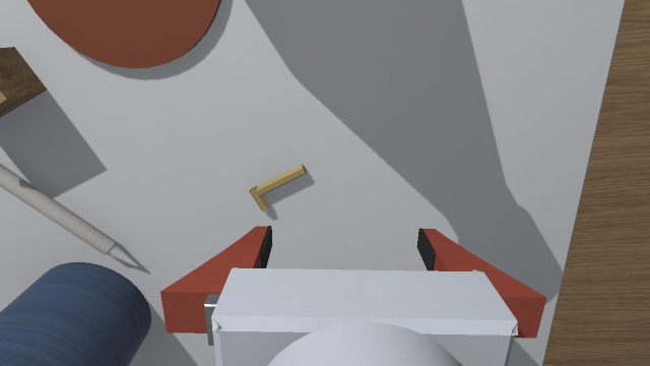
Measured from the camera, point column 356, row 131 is 21.2 centimeters away.
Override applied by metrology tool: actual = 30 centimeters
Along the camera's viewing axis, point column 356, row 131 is 30 centimeters out.
